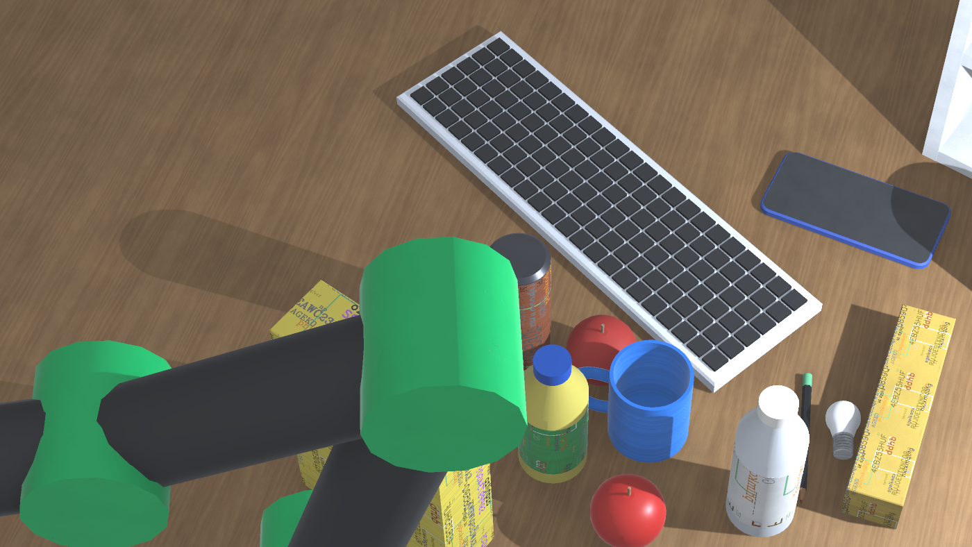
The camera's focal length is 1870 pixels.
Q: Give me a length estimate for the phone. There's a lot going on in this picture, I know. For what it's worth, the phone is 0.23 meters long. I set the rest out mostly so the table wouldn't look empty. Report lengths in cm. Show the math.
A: Physical size = 23.0 cm (given)
Answer: 23.0 cm
